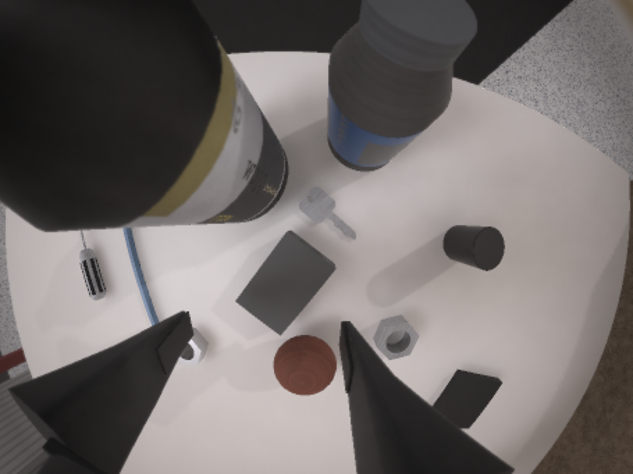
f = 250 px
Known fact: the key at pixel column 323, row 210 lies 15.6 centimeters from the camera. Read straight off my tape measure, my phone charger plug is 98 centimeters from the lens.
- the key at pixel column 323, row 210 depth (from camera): 15.6 centimeters
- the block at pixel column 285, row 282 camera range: 14.4 centimeters
